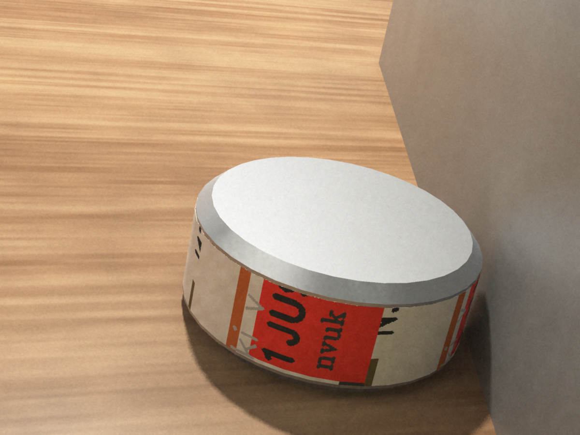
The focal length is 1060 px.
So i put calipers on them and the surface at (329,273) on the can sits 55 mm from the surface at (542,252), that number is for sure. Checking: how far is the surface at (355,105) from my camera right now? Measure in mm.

501 mm

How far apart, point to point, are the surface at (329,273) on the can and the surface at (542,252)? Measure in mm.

55 mm

